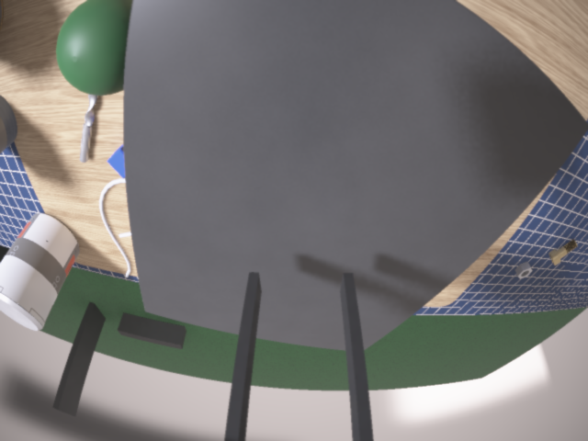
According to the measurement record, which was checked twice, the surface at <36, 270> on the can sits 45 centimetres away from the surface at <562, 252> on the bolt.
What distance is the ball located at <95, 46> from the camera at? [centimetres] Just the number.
7.1
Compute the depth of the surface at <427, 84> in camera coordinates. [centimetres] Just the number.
6.1
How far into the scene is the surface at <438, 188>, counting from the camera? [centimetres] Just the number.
8.3
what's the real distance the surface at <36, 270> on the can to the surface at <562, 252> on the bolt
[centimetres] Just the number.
45
